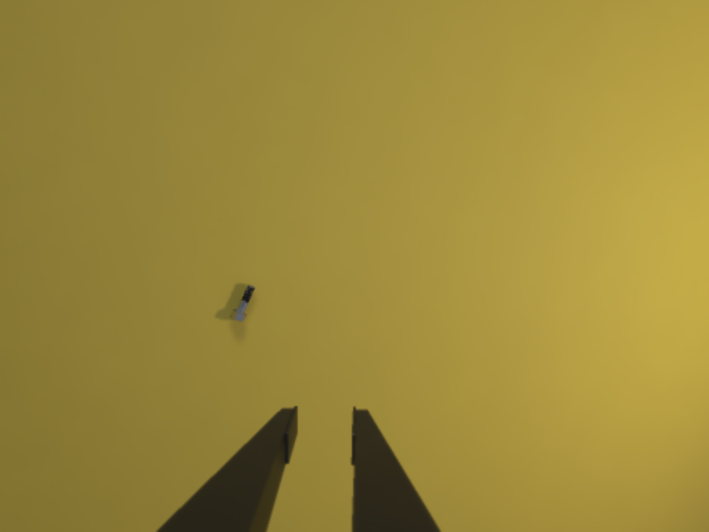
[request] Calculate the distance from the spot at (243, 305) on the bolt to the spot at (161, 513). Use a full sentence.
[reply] A straight line from the spot at (243, 305) on the bolt to the spot at (161, 513) would be 13.1 cm long.
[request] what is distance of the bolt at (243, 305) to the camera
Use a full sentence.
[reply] In camera coordinates, the bolt at (243, 305) has a depth of 23.5 cm.
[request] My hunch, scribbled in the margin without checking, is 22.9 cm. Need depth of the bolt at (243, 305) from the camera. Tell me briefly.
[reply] The bolt at (243, 305) sits 23.5 cm from the camera.
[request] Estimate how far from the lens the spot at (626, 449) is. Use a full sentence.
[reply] The spot at (626, 449) has a depth from the camera of 44.8 cm.
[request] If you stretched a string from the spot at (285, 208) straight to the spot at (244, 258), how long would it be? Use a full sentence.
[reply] Taking depth into account, the spot at (285, 208) and the spot at (244, 258) are 3.7 cm apart.
